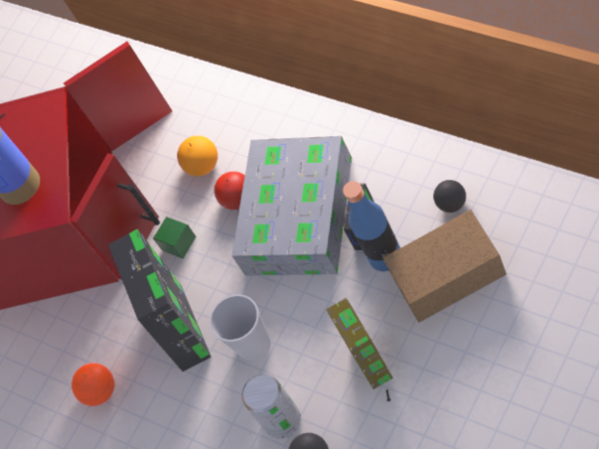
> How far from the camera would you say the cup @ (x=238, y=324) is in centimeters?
256 centimetres.
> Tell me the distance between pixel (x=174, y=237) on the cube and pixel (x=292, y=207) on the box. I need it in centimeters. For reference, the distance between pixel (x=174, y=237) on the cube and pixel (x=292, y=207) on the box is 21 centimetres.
I get 21 centimetres.
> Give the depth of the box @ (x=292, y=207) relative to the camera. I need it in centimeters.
It's 239 centimetres away.
